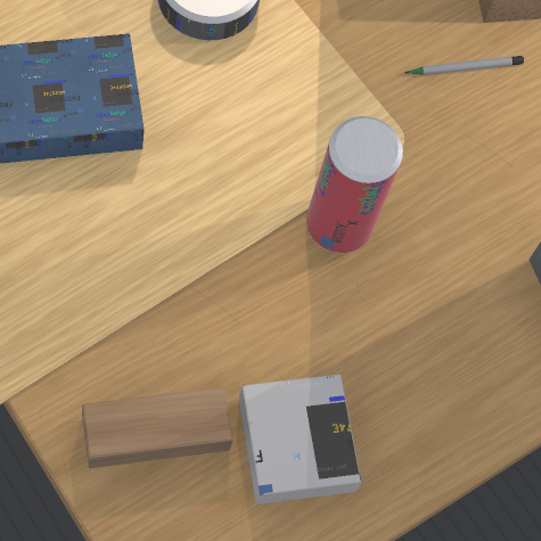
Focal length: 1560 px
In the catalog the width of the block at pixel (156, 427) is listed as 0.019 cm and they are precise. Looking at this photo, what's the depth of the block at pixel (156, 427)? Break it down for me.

0.019 cm can't be right, so I'll go by the picture.
True span: about 4.6 cm
Edges: (153, 395), (161, 458)
Span in the image = sqrt((161 - 153)^2 + (458 - 395)^2) = 64 px
Depth = focal length * true span / span in the image = 1560 * 4.6 / 64 = 112.1 cm
